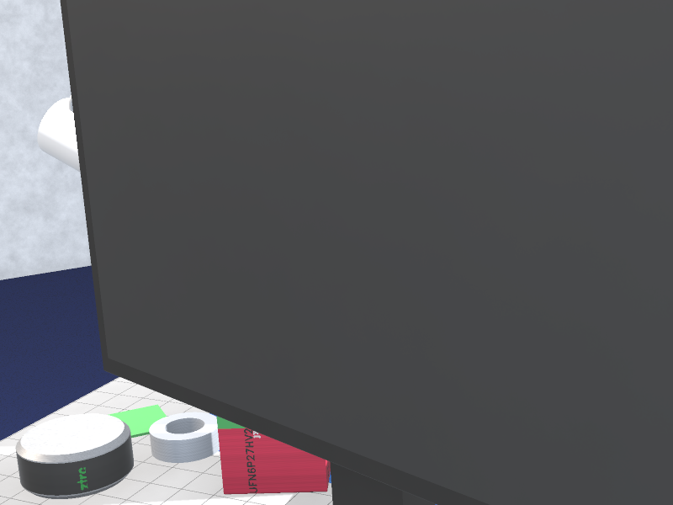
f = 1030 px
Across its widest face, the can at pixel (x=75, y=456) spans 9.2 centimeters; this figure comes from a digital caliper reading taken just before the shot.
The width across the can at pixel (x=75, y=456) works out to 9.2 centimeters.
